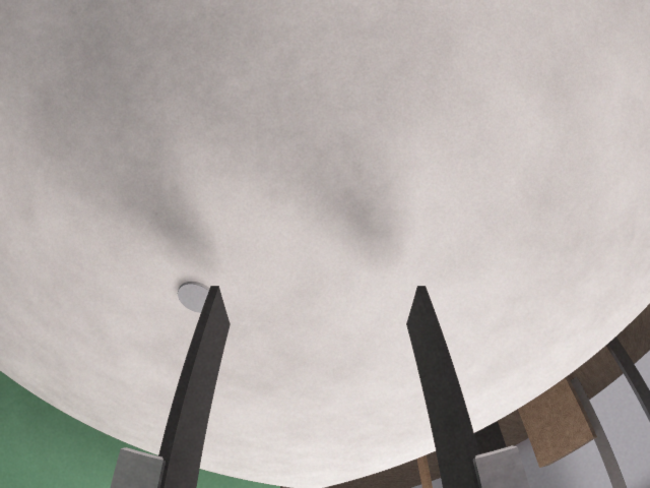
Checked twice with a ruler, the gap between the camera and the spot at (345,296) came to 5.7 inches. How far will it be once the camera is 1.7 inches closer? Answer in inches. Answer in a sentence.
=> It works out to 4 inches.
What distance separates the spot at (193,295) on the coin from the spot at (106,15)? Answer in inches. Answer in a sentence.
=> I get 5.1 inches.
